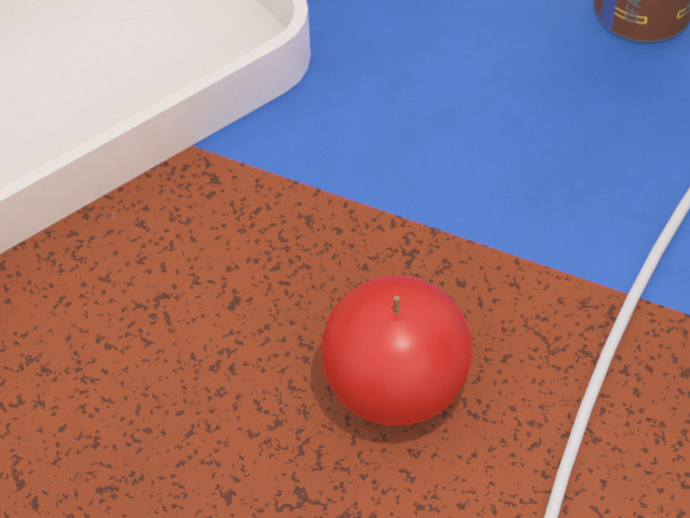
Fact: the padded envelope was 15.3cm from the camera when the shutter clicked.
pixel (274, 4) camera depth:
85.9cm
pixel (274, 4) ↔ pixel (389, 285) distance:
22.3cm
